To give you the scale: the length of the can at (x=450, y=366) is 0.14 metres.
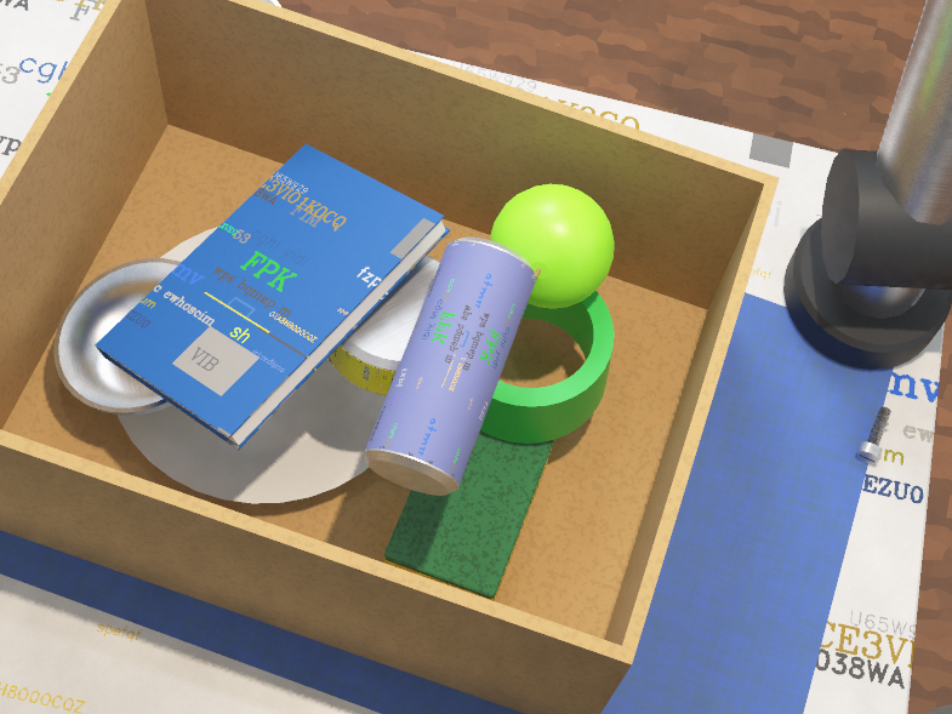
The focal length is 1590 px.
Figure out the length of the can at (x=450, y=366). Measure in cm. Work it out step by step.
Real span: about 14.0 cm (your figure)
So the length is 14.0 cm.
